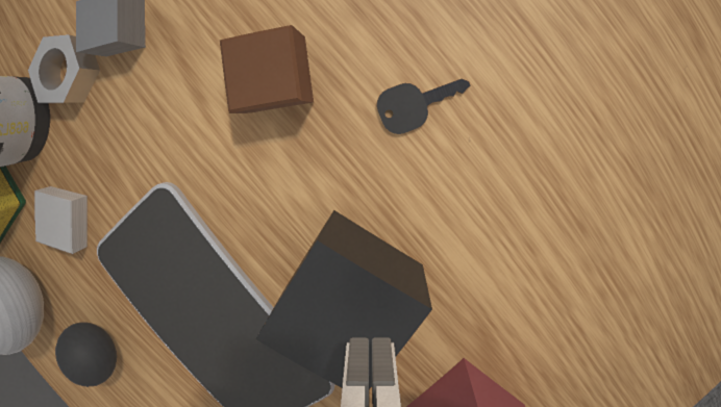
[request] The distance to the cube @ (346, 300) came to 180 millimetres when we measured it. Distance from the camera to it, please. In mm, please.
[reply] 180 millimetres from the camera.
